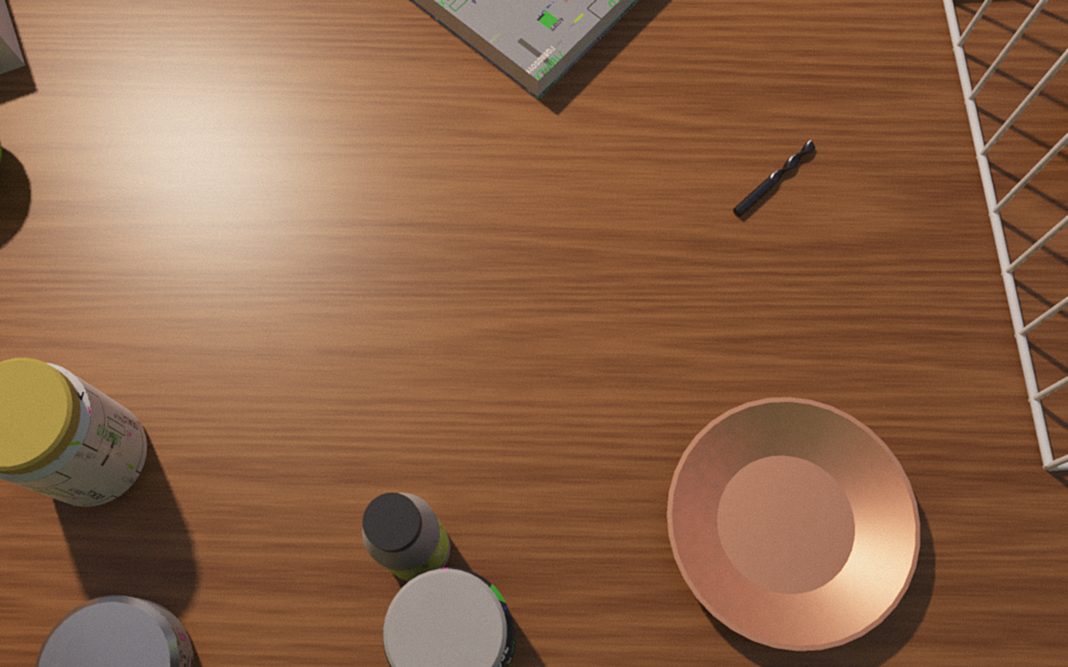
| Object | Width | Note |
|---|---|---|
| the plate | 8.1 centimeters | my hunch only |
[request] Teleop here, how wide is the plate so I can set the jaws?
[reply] 15.5 centimeters
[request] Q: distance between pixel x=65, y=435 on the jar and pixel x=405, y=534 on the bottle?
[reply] 19.8 centimeters
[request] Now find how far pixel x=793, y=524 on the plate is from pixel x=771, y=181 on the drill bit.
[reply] 24 centimeters
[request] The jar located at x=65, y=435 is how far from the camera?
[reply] 56.9 centimeters
